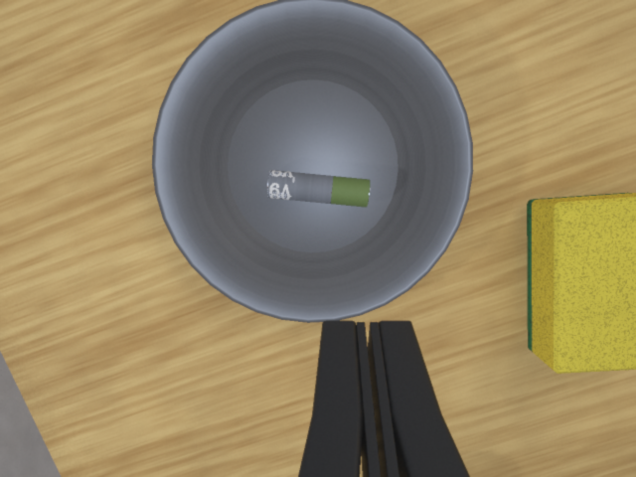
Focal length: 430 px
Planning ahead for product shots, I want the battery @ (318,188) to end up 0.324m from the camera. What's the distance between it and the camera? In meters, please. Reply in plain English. The battery @ (318,188) sits about 0.272m away.
